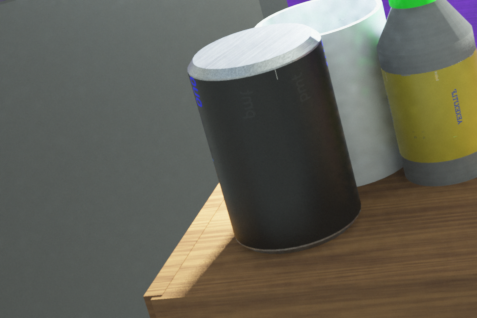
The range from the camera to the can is 0.635 m.
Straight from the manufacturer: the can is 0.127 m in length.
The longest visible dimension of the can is 0.127 m.
